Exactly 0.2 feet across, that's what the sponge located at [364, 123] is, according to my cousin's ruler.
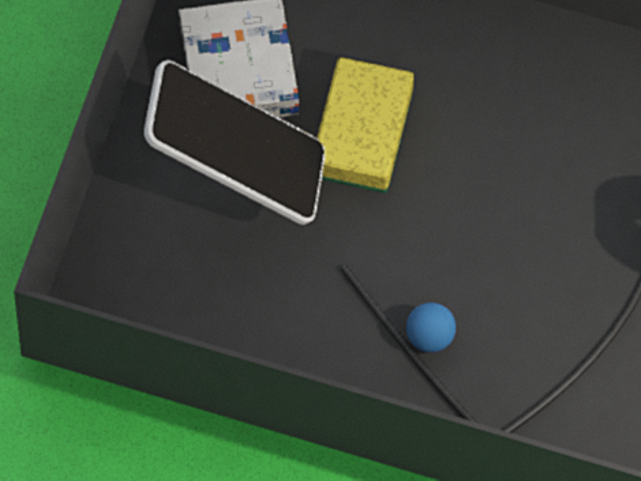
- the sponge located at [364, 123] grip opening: 0.2 feet
